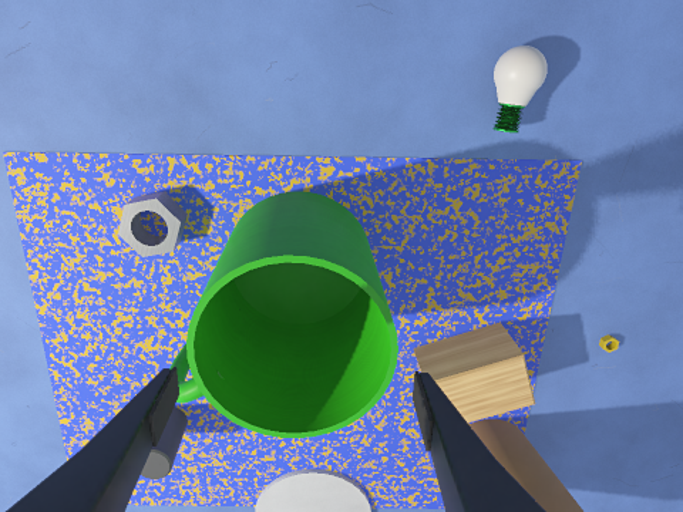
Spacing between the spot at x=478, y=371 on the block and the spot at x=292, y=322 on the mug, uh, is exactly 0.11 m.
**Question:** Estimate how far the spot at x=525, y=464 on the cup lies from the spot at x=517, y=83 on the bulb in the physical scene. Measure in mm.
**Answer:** 211 mm

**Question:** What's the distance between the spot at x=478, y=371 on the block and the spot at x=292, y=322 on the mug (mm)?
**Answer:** 110 mm, going by the figure you gave.

